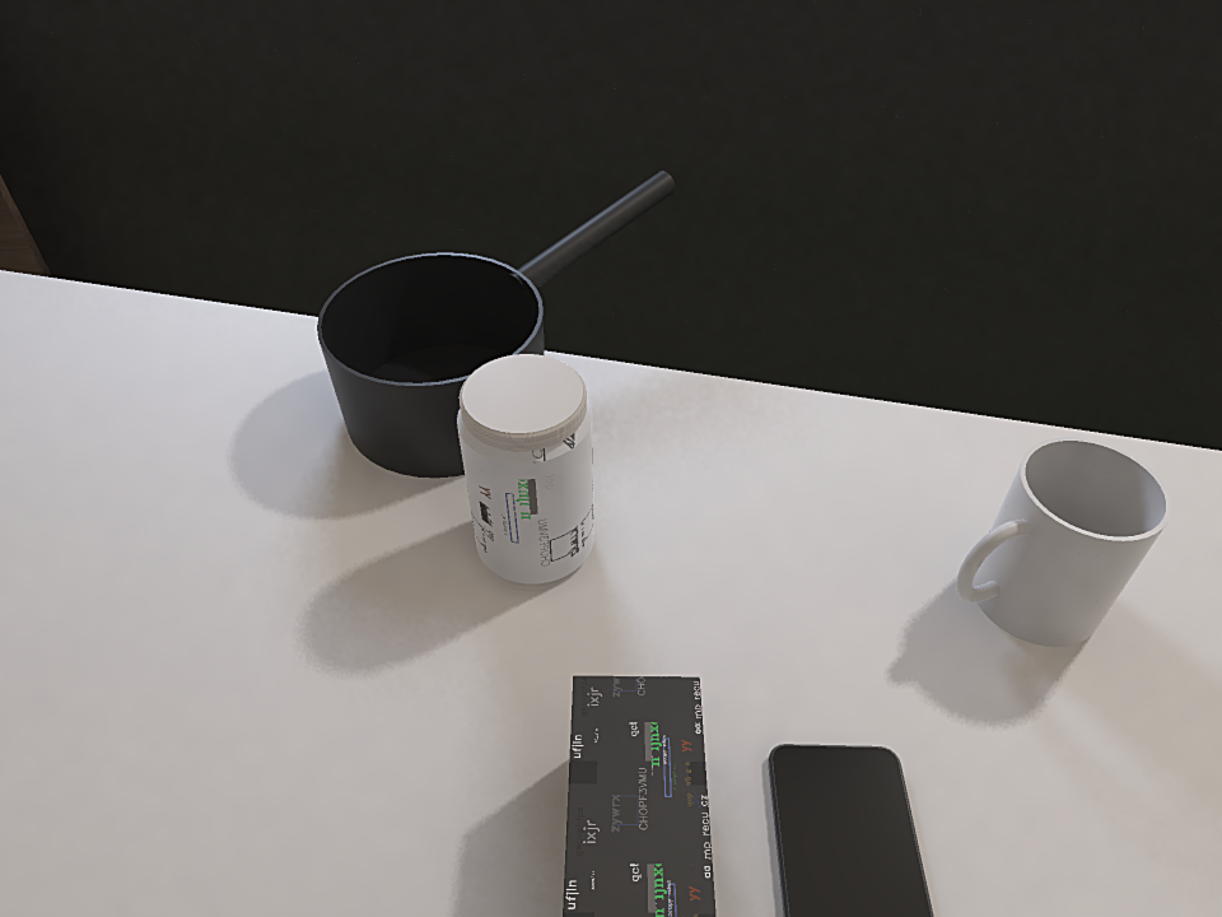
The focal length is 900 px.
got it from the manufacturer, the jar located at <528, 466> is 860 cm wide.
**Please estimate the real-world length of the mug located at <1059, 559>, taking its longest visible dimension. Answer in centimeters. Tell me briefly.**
Looks like 13.4 cm.

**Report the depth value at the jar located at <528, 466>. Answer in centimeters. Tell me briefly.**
53.6 cm from the camera.

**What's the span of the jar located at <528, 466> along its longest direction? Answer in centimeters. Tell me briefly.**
Around 15.5 cm long.

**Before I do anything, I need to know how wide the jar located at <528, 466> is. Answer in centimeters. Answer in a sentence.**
About 8 cm, going by the photo. Is 860 cm a typo?

